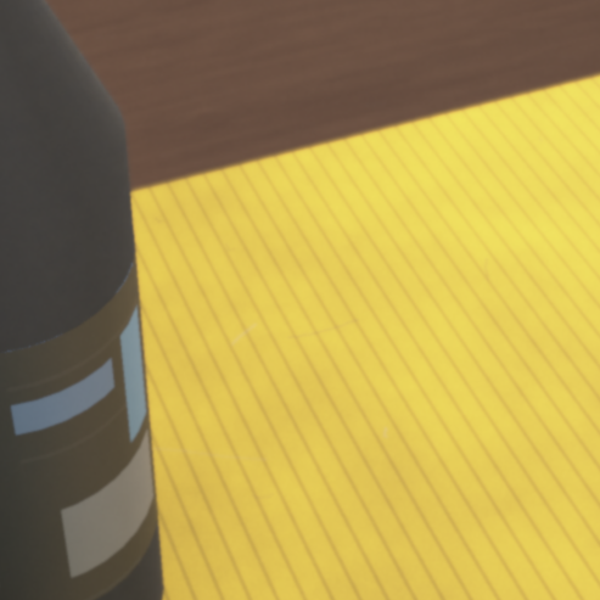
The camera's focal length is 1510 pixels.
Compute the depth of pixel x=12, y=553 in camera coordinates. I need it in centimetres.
42.2 cm or so.
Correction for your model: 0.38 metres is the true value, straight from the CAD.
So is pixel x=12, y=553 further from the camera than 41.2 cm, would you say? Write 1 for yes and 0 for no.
0
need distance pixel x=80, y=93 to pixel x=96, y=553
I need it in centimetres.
It comes to 13.3 cm.
